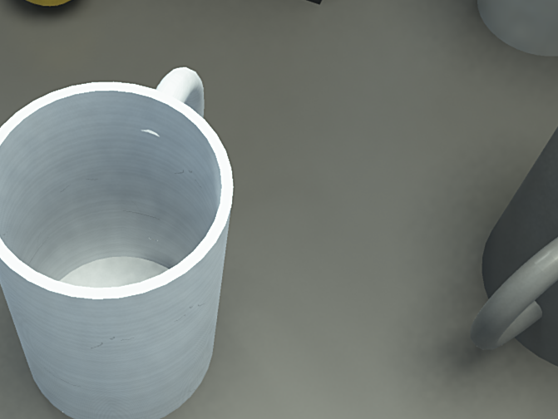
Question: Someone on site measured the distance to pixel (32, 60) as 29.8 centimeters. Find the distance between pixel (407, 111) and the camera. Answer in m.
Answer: ~0.304 meters

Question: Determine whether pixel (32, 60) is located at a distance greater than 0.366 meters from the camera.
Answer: No

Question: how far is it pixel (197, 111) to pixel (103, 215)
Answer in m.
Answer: ~0.038 meters

